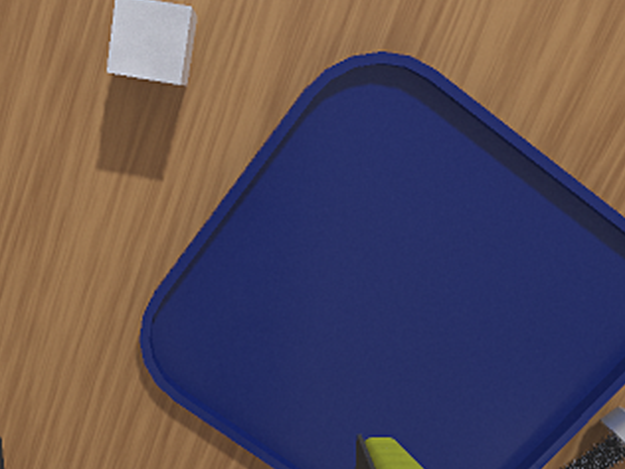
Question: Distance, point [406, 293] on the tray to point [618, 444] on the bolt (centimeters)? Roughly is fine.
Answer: ~14 cm

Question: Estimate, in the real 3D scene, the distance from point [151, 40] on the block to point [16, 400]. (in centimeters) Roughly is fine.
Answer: ~22 cm

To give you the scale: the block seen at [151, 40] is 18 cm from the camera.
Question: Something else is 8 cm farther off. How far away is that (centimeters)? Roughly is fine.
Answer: 26 cm

